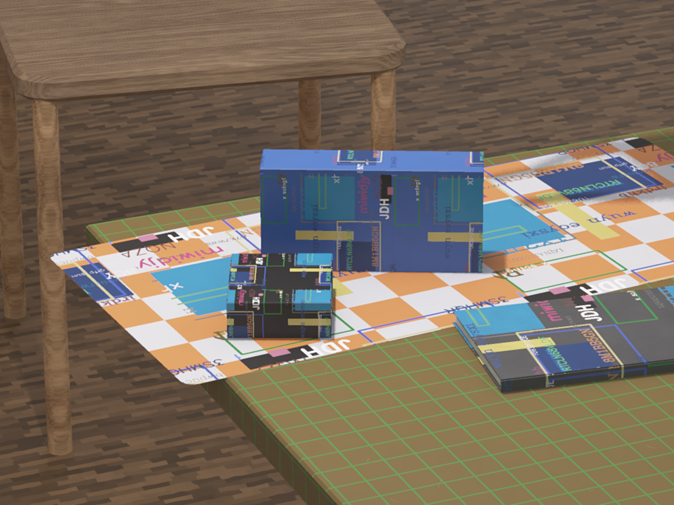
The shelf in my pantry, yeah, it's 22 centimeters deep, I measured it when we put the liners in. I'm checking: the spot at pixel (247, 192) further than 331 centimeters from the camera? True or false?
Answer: True.
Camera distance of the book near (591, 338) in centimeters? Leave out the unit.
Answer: 224
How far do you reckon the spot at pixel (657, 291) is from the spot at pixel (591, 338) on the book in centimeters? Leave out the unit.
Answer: 10
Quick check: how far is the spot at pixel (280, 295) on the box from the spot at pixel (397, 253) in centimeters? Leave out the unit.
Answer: 14
